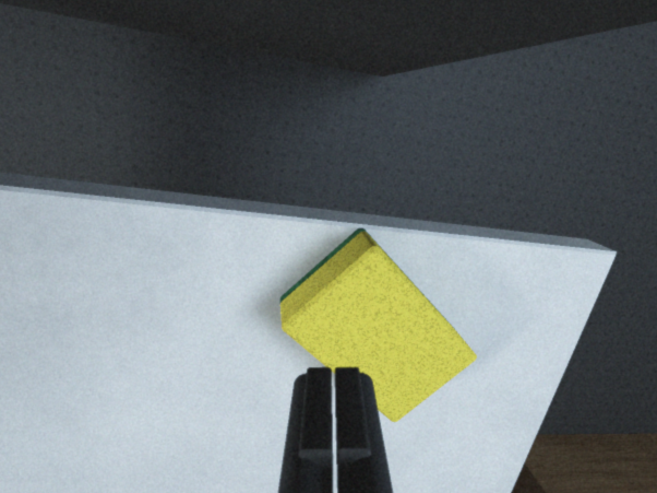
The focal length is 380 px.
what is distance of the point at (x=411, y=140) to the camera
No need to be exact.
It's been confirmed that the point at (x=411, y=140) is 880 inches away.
Roughly 37 inches. The 880 inches figure must have the wrong number or unit.
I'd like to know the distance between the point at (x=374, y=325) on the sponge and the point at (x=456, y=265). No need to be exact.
About 3 inches.
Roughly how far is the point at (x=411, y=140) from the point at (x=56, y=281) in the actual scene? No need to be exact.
It comes to 34 inches.
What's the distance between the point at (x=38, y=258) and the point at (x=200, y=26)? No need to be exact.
I'd say 21 inches.
